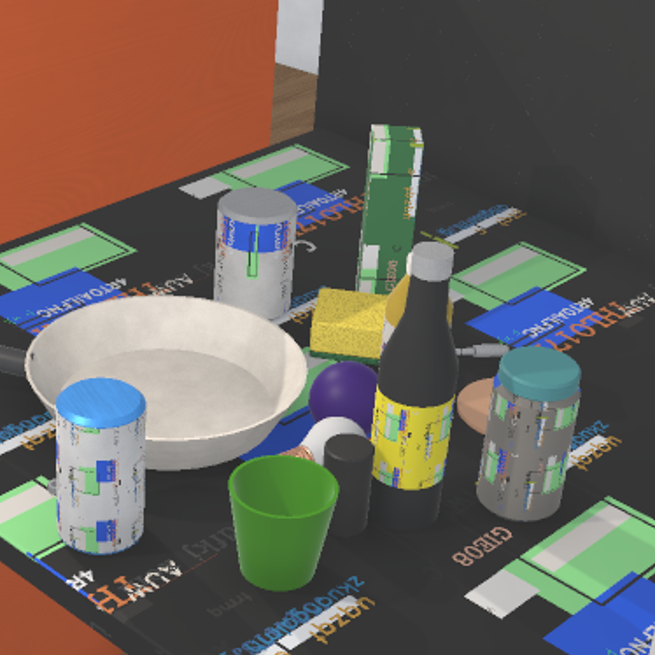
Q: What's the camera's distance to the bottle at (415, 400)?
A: 1.22 m
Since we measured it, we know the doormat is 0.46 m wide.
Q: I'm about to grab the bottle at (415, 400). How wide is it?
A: 0.06 m
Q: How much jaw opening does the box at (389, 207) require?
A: 0.05 m
